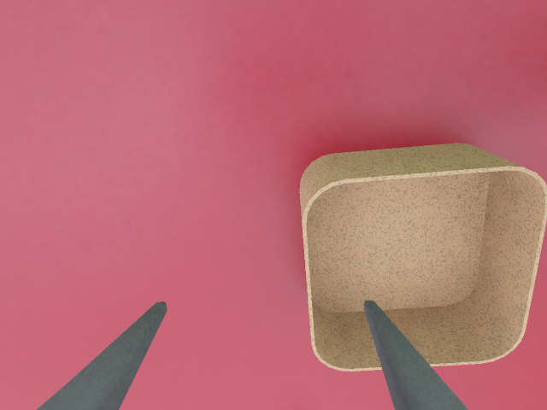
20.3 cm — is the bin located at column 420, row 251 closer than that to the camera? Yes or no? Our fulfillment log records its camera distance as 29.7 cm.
No
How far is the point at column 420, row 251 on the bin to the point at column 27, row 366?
39.7 cm
